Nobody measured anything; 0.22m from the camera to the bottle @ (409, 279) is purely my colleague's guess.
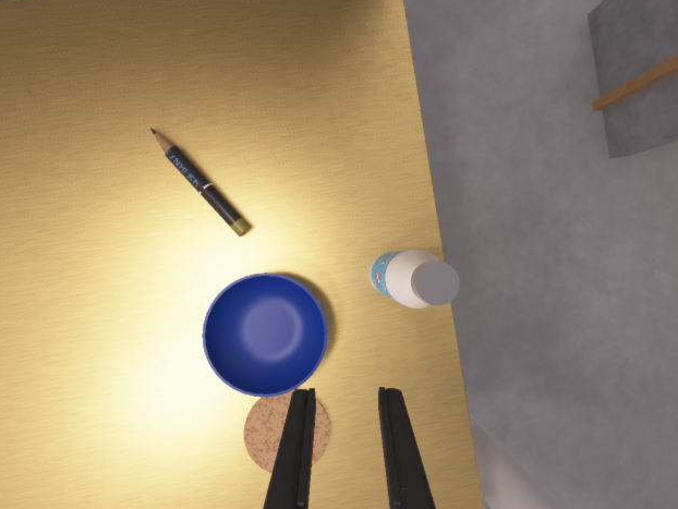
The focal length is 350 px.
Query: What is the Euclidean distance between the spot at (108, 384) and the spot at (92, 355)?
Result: About 0.034m.
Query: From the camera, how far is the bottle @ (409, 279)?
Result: About 0.253m from the camera.
